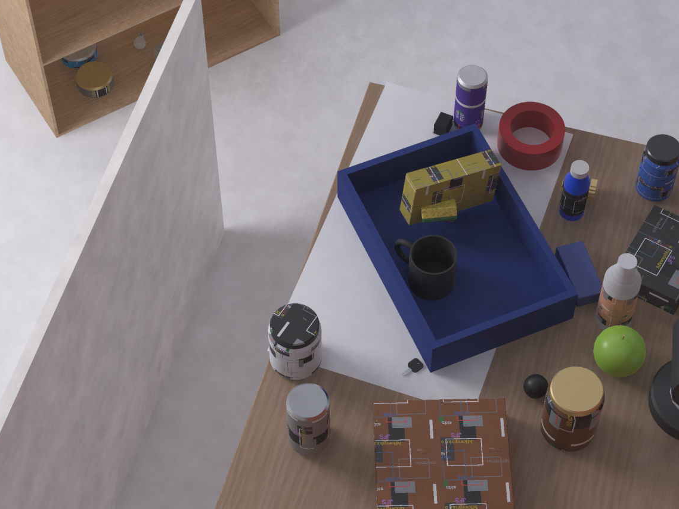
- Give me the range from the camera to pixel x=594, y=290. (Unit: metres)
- around 2.82 m
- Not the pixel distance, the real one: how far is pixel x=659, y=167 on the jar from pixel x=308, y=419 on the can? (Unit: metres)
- around 0.76 m
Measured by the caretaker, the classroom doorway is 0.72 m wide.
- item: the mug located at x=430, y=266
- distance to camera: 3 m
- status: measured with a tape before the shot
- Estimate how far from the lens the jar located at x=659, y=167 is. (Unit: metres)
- around 3 m
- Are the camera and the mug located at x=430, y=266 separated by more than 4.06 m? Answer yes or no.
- no
